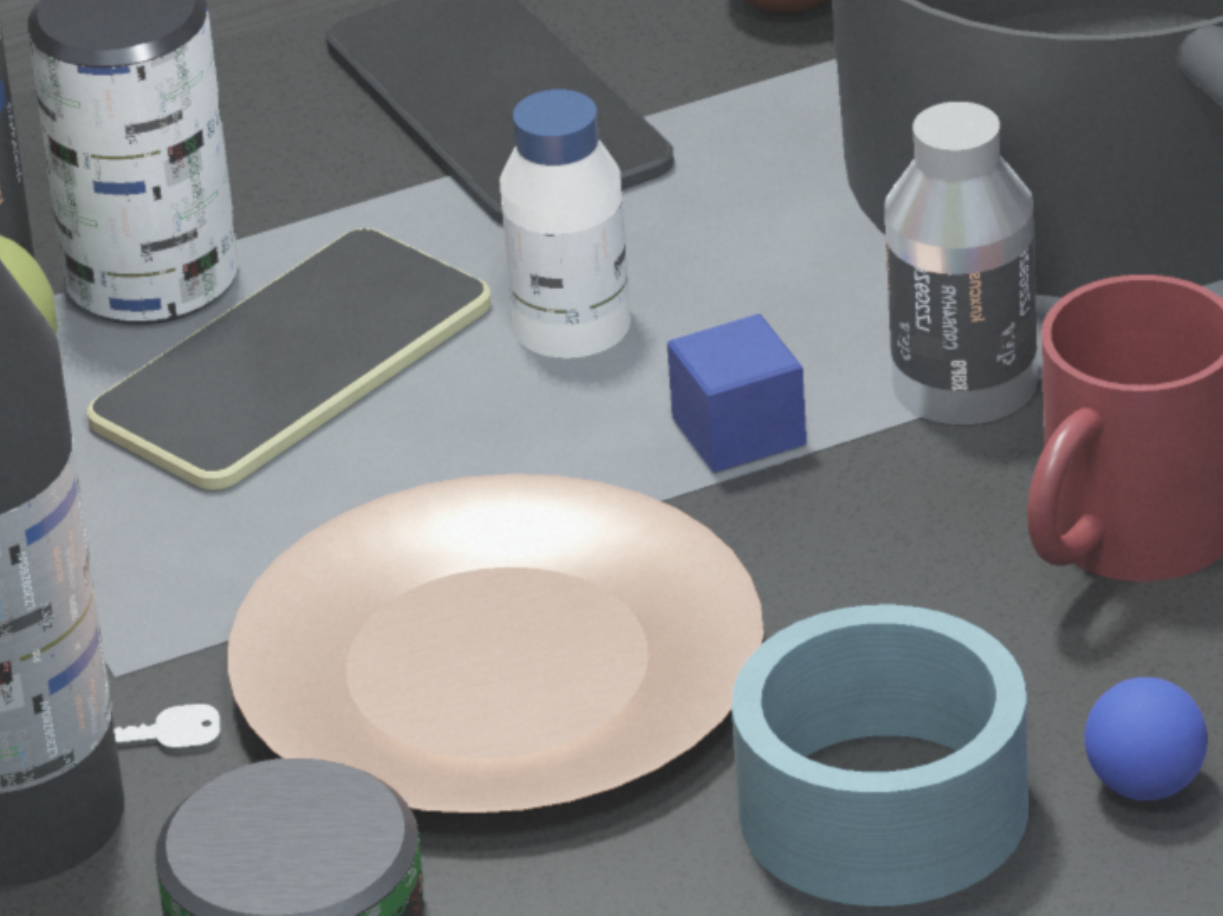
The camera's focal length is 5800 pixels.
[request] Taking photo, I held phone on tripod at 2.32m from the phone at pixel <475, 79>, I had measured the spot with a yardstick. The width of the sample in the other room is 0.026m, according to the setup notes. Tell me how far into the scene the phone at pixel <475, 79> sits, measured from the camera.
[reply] Using the given value, 2.32m.
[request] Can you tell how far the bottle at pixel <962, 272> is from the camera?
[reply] The camera is 2.08m from the bottle at pixel <962, 272>.
